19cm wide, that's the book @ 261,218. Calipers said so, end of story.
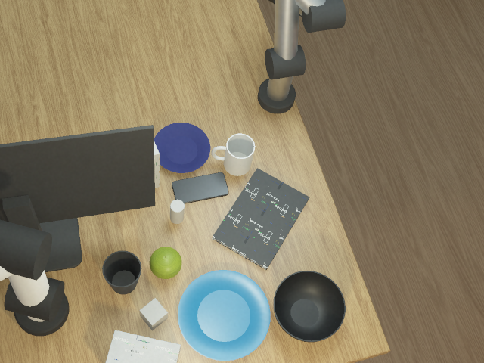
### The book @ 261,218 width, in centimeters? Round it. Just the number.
19

